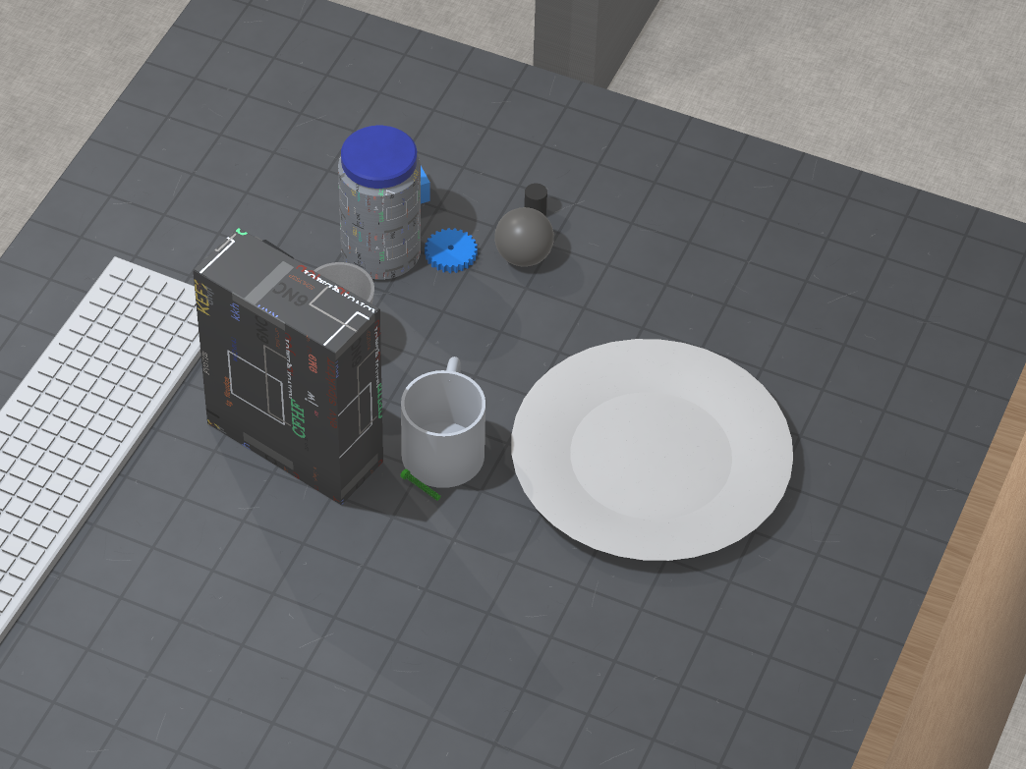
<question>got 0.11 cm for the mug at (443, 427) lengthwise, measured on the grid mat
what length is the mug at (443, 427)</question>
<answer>That 0.11 cm doesn't fit this picture. I'd estimate 0.11 m.</answer>
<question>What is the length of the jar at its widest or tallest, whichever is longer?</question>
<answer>I make the jar about 0.15 m.</answer>
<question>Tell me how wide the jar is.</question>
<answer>The jar: about 0.08 m.</answer>
